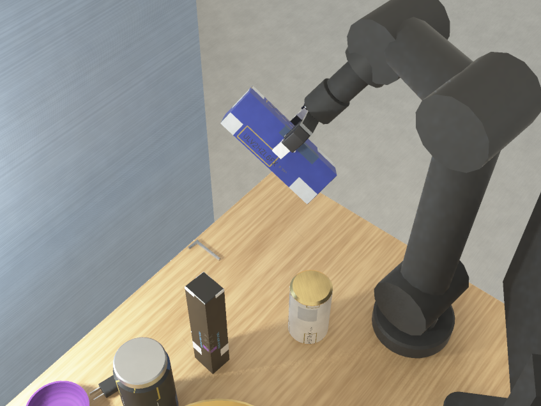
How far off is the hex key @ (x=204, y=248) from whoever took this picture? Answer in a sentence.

The distance from the camera to the hex key @ (x=204, y=248) is 132.1 cm.

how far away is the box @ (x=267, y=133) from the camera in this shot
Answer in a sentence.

The box @ (x=267, y=133) is at a depth of 116.4 cm.

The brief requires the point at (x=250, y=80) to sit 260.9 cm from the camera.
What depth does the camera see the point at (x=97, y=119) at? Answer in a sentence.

The depth of the point at (x=97, y=119) is 128.2 cm.

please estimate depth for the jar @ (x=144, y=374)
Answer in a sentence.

The range from the camera to the jar @ (x=144, y=374) is 99.6 cm.

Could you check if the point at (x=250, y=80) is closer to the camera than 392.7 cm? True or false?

True

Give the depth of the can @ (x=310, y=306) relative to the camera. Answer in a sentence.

The z-distance from the camera to the can @ (x=310, y=306) is 111.1 cm.

